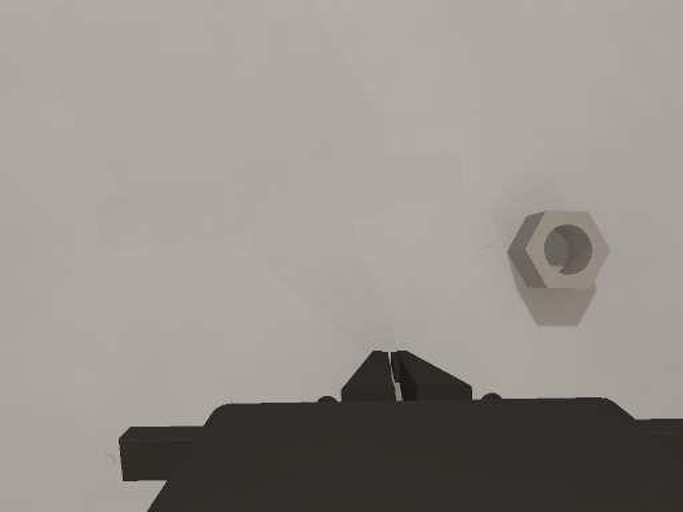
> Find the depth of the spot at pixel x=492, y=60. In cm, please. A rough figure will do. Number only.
17
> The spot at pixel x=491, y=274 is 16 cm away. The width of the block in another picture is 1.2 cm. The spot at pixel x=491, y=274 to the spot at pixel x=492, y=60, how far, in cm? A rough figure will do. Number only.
8
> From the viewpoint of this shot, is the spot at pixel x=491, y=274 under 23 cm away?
Yep.
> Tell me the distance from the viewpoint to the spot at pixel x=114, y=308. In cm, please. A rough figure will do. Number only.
15
